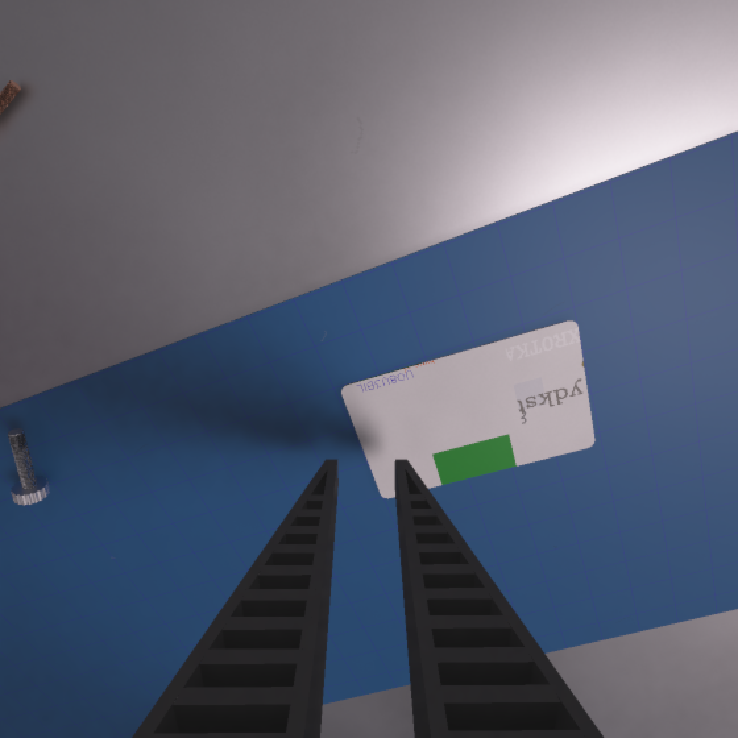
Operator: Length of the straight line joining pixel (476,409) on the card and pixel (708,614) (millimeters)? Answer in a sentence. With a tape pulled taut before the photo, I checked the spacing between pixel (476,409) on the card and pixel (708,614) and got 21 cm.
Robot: It comes to 210 mm.
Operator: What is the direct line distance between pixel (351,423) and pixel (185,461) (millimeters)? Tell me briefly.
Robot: Straight line: 89 mm.
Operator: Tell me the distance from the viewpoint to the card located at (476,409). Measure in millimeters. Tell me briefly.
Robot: Depth: 223 mm.
